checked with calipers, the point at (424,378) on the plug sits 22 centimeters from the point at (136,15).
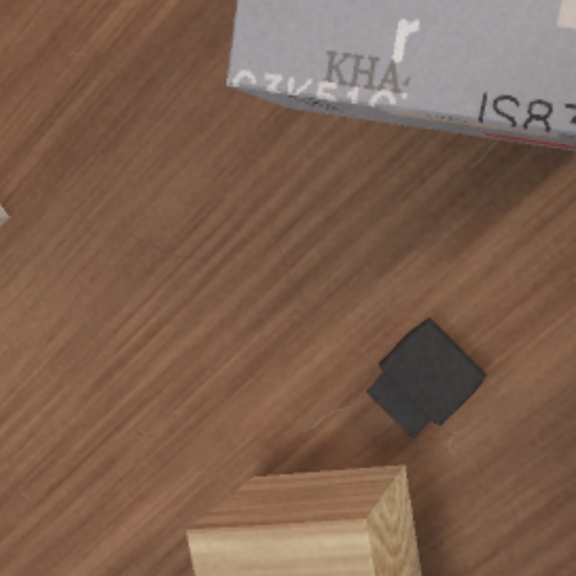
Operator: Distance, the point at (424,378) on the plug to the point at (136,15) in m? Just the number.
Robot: 0.22
